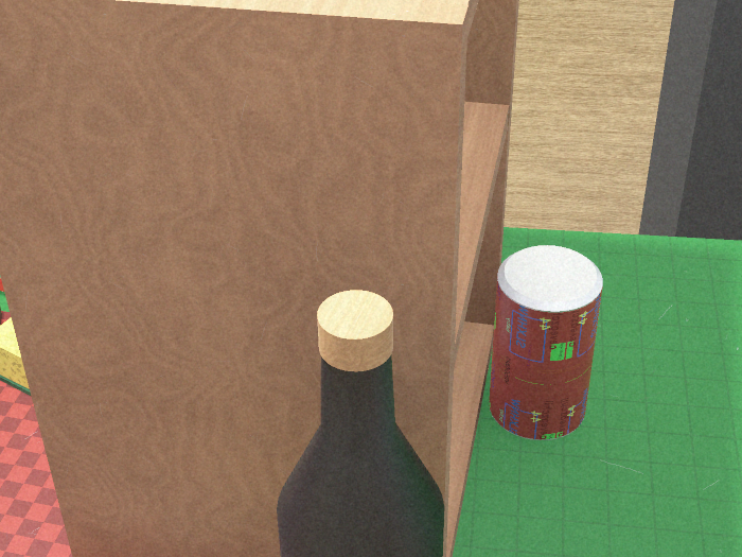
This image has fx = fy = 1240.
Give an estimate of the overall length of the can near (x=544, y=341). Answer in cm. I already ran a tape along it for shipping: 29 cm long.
29 centimeters

